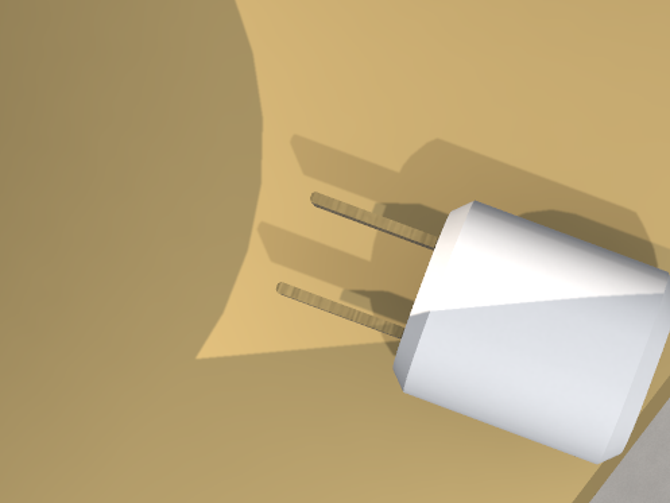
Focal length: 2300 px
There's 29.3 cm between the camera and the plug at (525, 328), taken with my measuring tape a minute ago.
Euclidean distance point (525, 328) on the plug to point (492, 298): 0.6 cm
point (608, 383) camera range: 29.2 cm
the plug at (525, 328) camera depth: 29.3 cm
